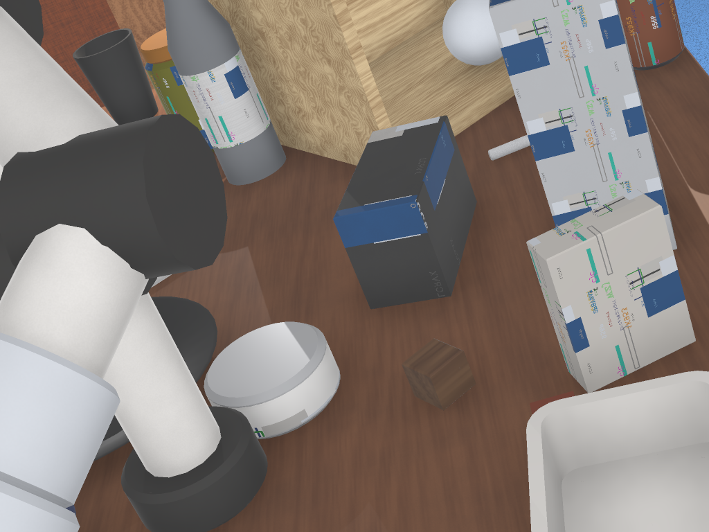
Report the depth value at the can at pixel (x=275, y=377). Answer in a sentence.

That's 0.735 metres.

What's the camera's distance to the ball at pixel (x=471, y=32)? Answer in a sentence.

Its depth is about 1.061 metres.

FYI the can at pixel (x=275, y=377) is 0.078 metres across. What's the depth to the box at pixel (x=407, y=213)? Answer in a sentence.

It's 0.783 metres away.

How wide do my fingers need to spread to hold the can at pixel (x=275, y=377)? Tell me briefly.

0.078 metres

